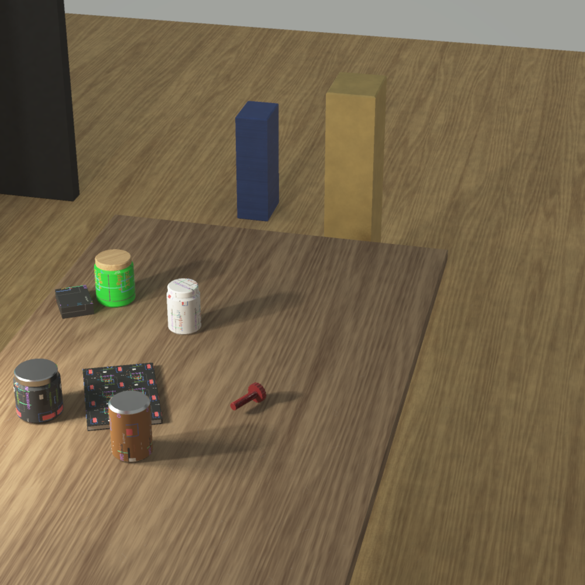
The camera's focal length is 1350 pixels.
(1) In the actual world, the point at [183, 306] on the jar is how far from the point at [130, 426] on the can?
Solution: 0.45 metres
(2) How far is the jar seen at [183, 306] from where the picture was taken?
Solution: 2.77 metres
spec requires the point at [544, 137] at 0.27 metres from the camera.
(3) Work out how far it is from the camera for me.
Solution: 5.74 metres
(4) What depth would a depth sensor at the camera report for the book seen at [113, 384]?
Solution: 2.62 metres
